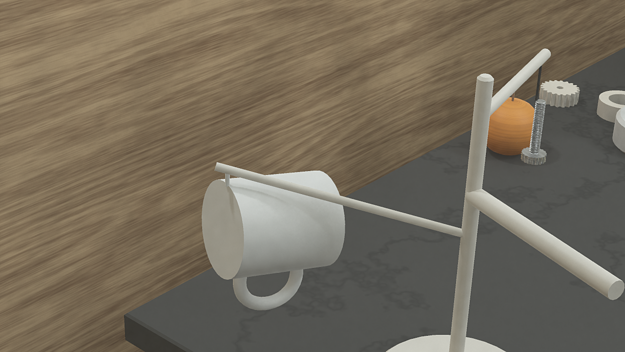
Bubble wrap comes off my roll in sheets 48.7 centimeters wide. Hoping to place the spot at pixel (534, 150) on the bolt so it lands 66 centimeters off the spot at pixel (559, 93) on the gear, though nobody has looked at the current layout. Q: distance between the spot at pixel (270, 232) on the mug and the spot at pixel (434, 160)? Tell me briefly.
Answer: Roughly 47.4 centimeters in a straight line.
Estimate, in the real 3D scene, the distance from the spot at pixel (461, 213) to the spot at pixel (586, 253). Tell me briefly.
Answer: That's roughly 12.9 centimeters.
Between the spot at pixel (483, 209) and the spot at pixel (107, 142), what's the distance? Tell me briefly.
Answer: Around 48.1 centimeters, point to point.
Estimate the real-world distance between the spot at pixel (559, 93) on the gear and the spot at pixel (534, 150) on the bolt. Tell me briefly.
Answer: It's about 50.6 centimeters.
